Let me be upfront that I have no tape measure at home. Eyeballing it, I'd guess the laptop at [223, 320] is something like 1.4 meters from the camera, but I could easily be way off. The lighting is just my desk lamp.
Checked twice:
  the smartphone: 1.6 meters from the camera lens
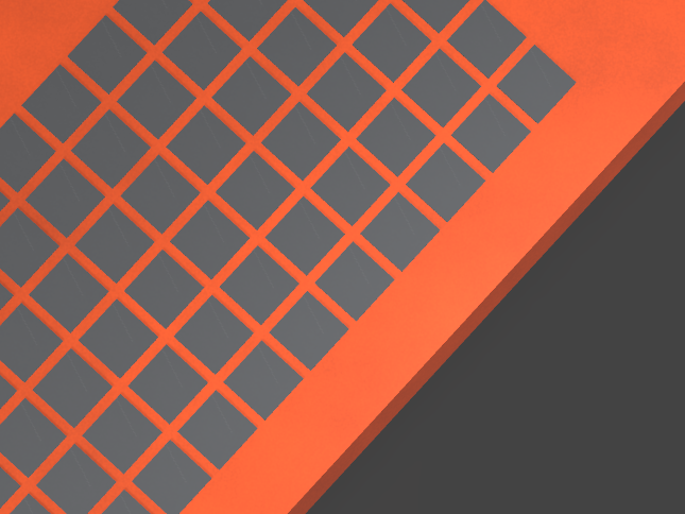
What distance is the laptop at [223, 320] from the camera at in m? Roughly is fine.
1.2 meters
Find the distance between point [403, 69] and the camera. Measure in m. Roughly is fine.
1.2 meters
